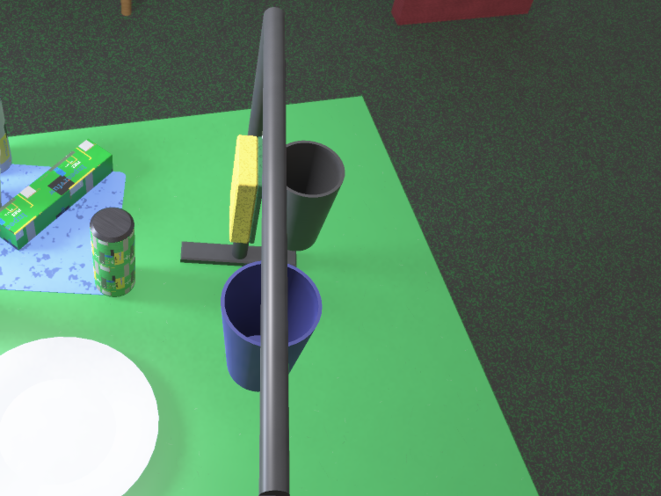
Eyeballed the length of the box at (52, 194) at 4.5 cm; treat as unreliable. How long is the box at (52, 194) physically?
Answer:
18.9 cm
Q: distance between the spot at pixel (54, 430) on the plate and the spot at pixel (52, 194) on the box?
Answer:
32.8 cm
